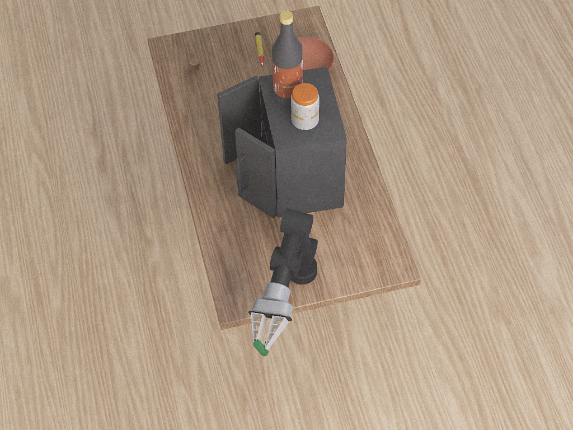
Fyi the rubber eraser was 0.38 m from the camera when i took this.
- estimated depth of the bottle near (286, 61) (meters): 3.01
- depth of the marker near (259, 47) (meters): 3.66
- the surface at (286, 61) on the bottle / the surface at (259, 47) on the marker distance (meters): 0.66
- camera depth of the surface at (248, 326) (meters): 3.98
